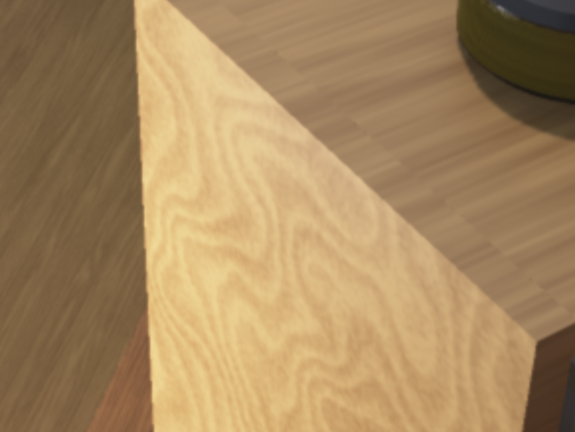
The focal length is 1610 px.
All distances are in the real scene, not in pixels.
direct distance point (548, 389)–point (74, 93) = 235.9cm.
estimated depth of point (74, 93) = 276.8cm.
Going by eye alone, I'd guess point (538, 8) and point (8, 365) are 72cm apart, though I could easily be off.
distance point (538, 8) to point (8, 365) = 184.8cm.
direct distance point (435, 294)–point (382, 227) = 2.8cm.
